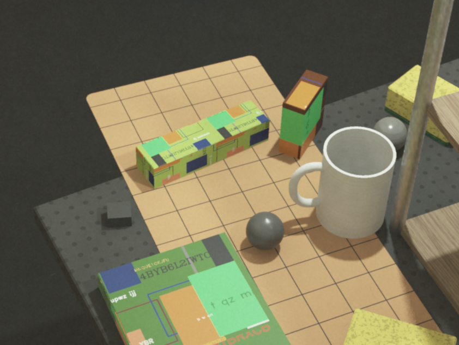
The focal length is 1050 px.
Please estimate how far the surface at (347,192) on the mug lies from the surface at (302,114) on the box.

13.1 cm

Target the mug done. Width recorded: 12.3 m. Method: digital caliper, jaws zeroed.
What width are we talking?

About 12.3 cm, going by the photo. Is 12.3 m a typo?

